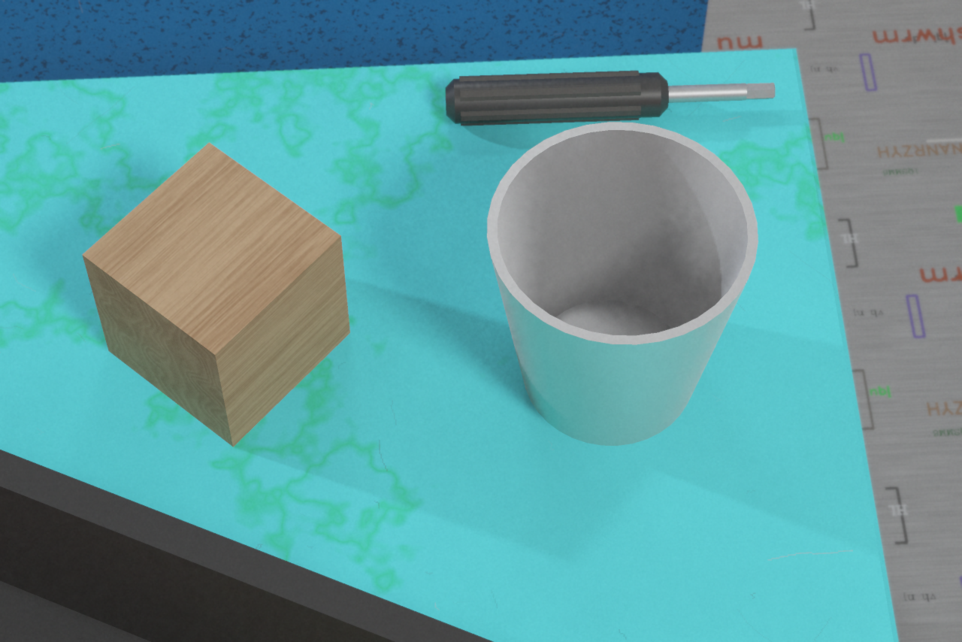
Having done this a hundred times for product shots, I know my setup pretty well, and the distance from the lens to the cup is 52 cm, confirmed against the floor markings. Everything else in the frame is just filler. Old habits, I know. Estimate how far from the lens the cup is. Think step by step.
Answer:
Distance ≈ 52.0 cm (from the question)
No estimate is needed, so the answer is 52.0 cm.
